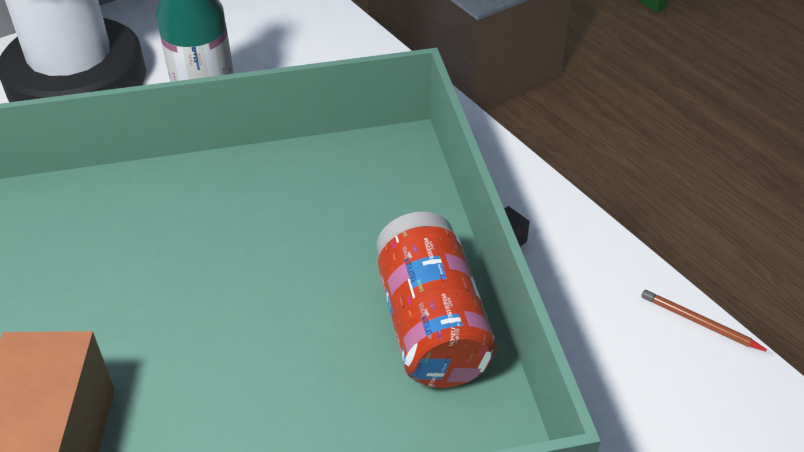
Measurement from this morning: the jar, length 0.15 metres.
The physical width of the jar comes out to 0.07 metres.
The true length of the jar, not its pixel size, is 0.15 metres.
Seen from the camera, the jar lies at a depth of 0.73 metres.
